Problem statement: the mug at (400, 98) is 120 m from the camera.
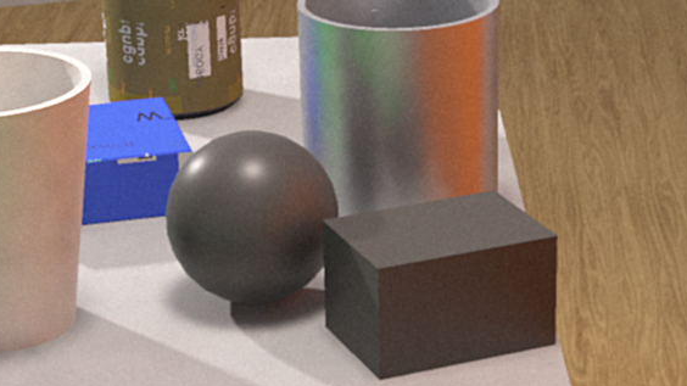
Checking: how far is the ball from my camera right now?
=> 0.818 m
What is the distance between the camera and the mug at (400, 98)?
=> It looks closer to 0.874 m, so I'd double-check that 120 m.
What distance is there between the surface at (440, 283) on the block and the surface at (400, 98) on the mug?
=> 0.114 m
